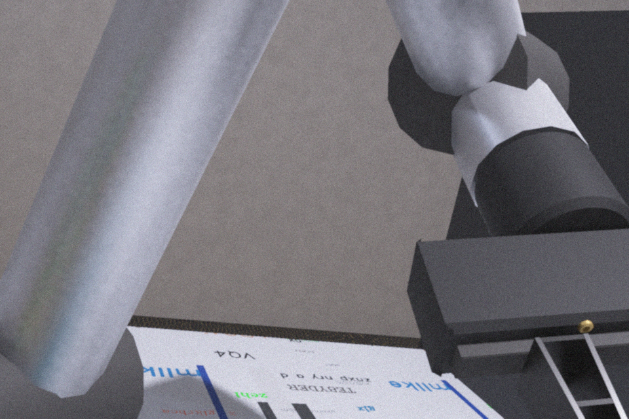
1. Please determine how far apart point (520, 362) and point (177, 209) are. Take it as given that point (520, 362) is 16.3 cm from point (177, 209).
16.3 cm
